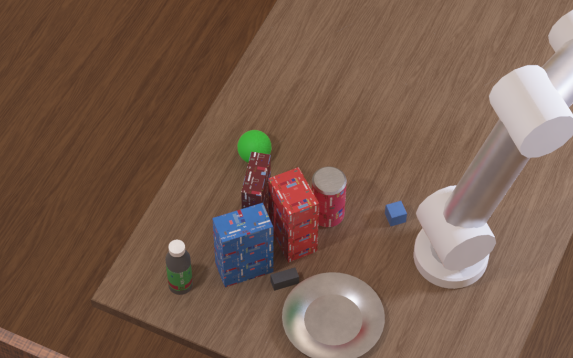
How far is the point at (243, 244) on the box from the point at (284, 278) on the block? 0.13 m
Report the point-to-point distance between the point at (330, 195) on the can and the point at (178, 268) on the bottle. 0.32 m
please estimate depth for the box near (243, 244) 2.88 m
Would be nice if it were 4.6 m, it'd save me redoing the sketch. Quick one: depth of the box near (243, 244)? 2.88 m
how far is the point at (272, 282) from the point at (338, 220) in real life 0.19 m
